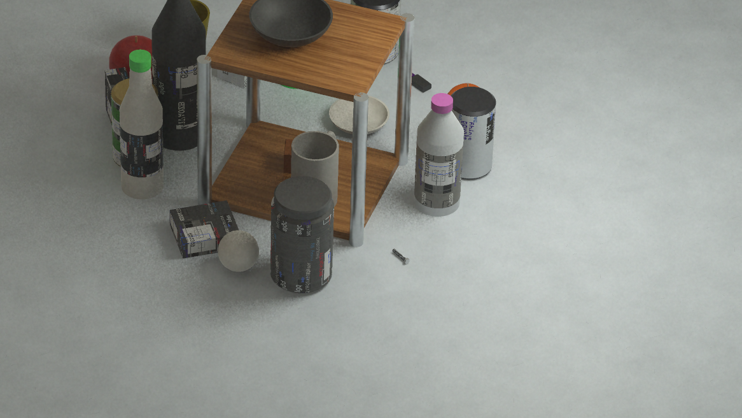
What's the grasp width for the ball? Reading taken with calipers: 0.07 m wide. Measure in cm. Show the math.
Actual span ≈ 7.0 cm (your figure)
There's nothing to calculate: the width is 7.0 cm.
